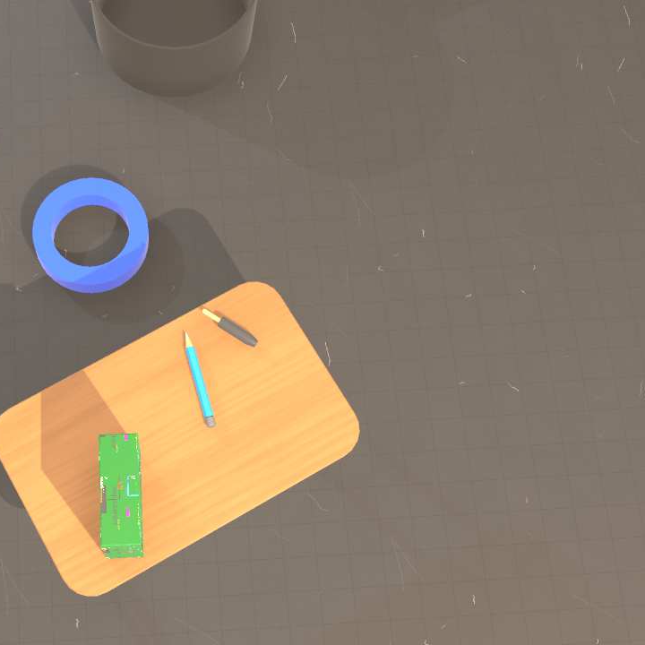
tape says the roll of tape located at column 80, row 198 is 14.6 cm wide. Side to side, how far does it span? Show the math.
Actual size ≈ 14.6 cm (your figure)
There's nothing to calculate: the width is 14.6 cm.
